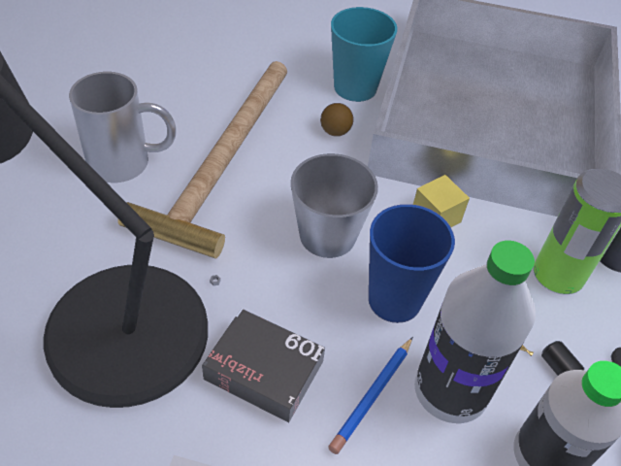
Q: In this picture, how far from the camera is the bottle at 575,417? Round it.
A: Approximately 52 cm.
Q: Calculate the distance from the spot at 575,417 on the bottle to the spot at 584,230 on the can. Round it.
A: Approximately 19 cm.
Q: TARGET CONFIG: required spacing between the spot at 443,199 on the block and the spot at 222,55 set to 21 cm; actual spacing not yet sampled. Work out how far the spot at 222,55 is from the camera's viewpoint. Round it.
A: Approximately 94 cm.
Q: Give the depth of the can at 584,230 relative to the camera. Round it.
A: Approximately 64 cm.
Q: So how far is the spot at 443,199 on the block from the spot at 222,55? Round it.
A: Approximately 38 cm.
